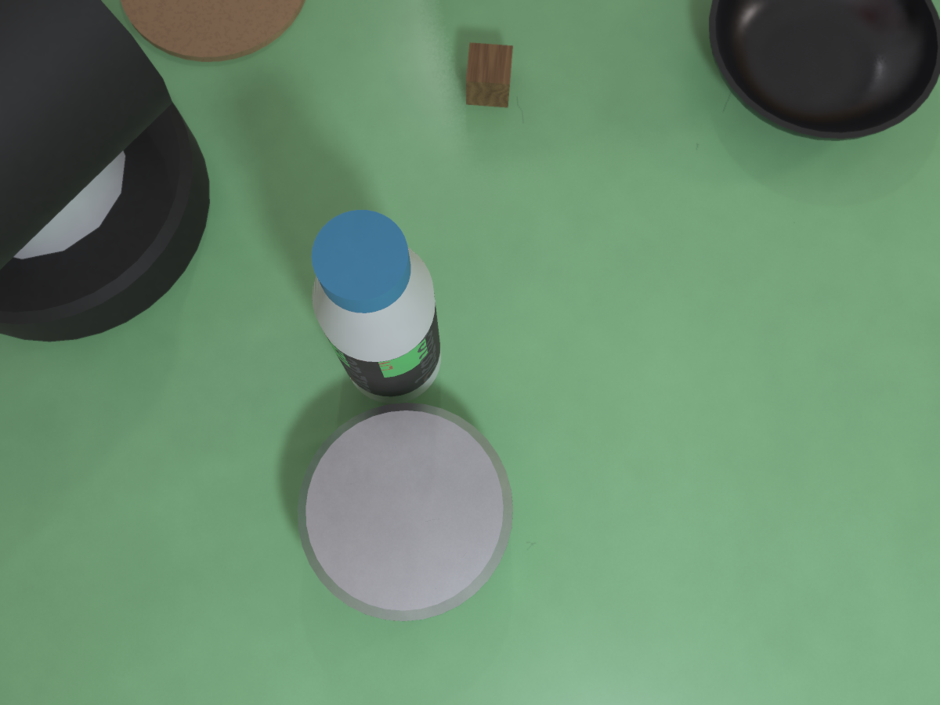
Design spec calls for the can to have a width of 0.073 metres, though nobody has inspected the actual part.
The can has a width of 0.084 metres.
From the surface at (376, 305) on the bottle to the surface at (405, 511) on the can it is 0.1 metres.
